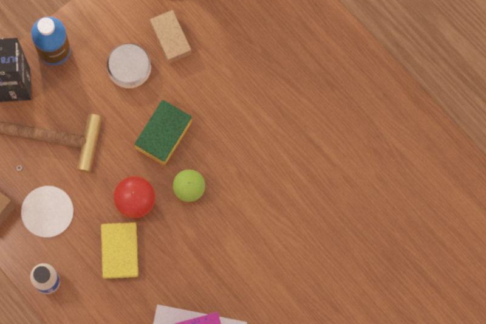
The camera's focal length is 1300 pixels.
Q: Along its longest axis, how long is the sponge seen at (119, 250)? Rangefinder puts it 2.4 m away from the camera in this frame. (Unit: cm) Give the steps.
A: Distance from the camera ≈ 240.0 cm (from the question)
Edges: (118, 223), (120, 278)
Size in the image = sqrt((120 - 118)^2 + (278 - 223)^2) = 55 px
Actual size = distance from the camera * size in the image / focal length = 240.0 * 55 / 1300 = 10.2 cm
